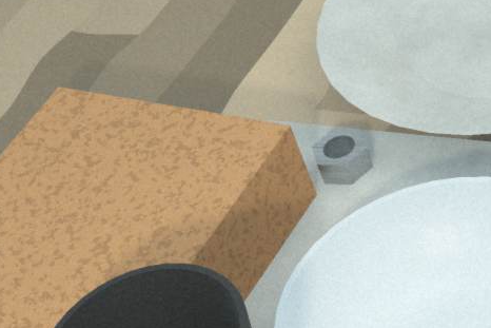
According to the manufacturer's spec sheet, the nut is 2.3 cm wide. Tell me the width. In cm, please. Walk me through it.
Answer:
Physical span = 2.3 cm, as given
There's nothing to calculate: the width is 2.3 cm.
